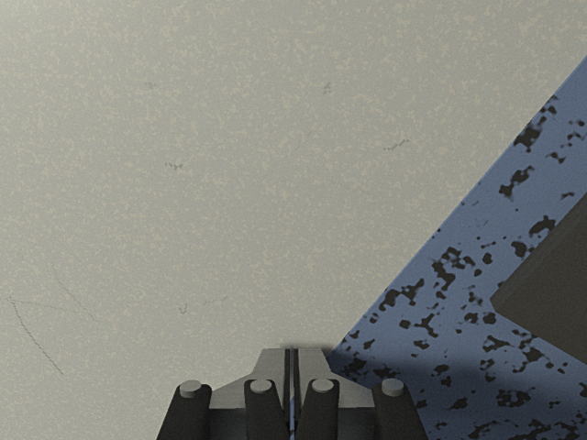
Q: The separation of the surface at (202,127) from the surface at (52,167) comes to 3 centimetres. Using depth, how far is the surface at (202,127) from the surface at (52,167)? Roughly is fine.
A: 3 centimetres
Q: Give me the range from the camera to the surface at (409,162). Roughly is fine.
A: 8 centimetres
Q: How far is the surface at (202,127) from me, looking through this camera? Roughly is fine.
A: 9 centimetres
